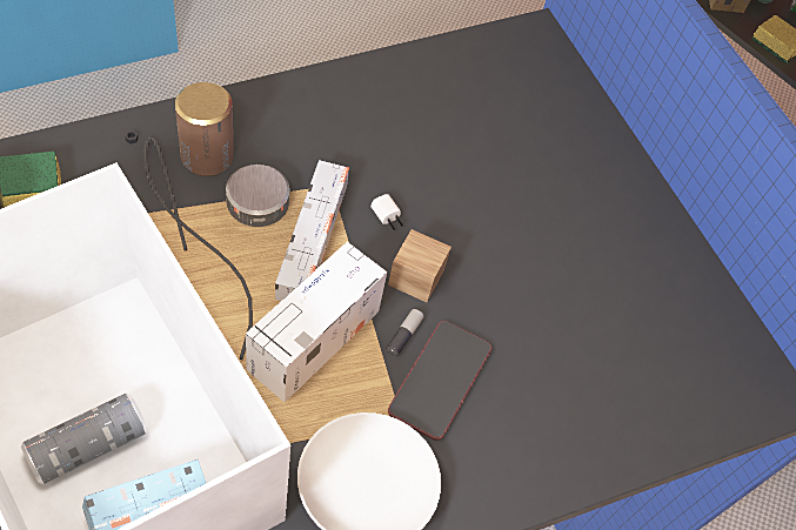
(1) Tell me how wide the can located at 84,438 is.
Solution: 5.1 cm
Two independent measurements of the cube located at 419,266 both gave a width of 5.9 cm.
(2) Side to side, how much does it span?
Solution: 5.9 cm
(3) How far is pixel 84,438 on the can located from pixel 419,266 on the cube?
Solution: 45.9 cm
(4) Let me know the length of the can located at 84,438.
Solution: 13.2 cm
